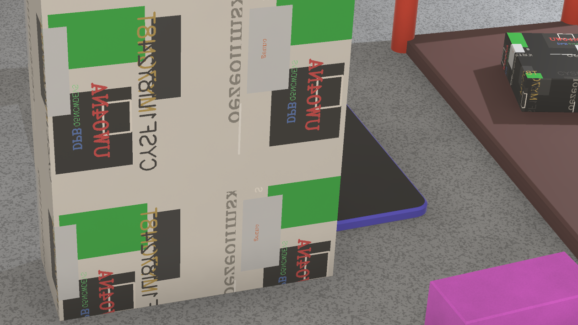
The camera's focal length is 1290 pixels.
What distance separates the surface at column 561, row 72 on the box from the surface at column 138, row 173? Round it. About 38 cm
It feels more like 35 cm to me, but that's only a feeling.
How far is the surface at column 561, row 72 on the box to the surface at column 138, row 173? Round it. About 38 cm
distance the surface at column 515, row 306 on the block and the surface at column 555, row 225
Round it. About 14 cm
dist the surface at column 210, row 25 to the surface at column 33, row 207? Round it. About 23 cm
